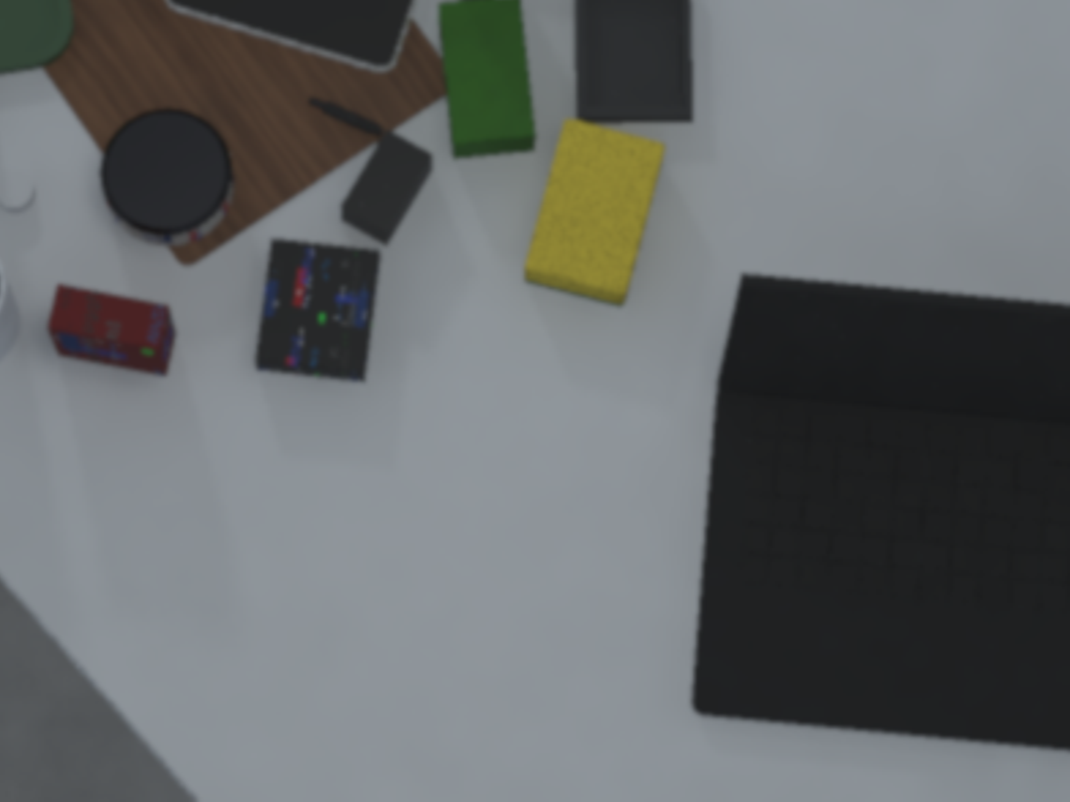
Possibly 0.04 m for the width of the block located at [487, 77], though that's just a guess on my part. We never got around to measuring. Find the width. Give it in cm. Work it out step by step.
Depth ≈ 265.3 cm
Edges: (447, 81), (528, 72)
Size in pixels = √((528 − 447)² + (81 − 72)²) = 81 px
Focal length ≈ 4110 px
Physical size = depth × size in pixels ÷ focal length = 265.3 × 81 ÷ 4110 = 5.2 cm
